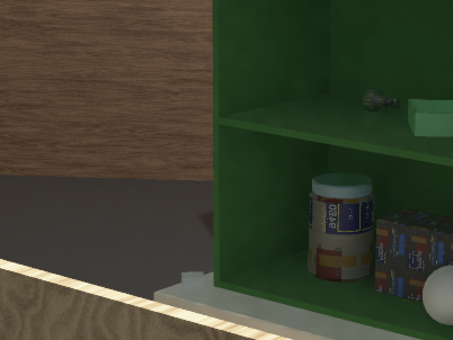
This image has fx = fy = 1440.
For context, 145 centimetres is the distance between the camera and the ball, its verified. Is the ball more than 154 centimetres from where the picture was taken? no
